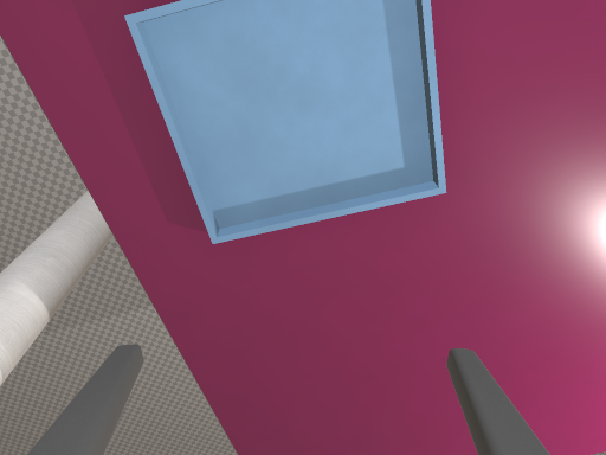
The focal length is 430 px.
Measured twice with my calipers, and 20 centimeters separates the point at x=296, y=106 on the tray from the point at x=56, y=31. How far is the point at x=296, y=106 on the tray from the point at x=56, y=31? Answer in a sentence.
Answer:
The direct distance between the point at x=296, y=106 on the tray and the point at x=56, y=31 works out to 20 centimeters.
